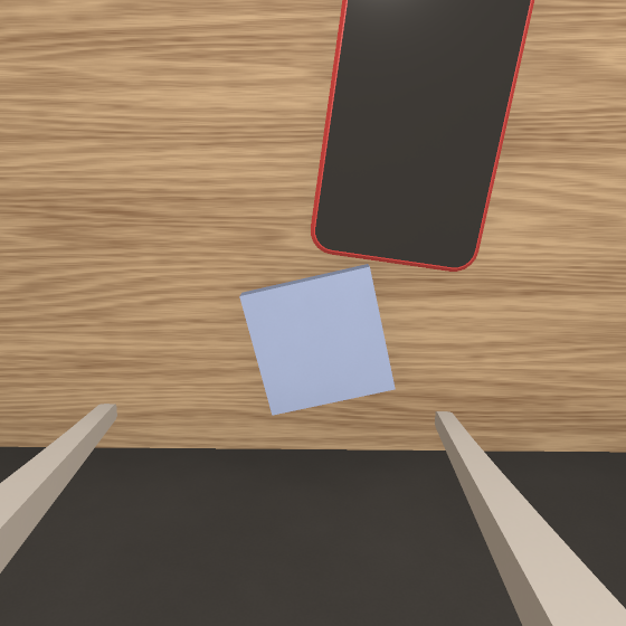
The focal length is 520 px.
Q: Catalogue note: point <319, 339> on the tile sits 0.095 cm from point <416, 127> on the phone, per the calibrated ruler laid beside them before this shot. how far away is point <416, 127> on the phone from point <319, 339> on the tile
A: Roughly 0.095 m. The 0.095 cm figure must have the wrong number or unit.
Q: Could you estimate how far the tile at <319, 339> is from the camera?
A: 0.227 m
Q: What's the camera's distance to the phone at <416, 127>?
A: 0.205 m
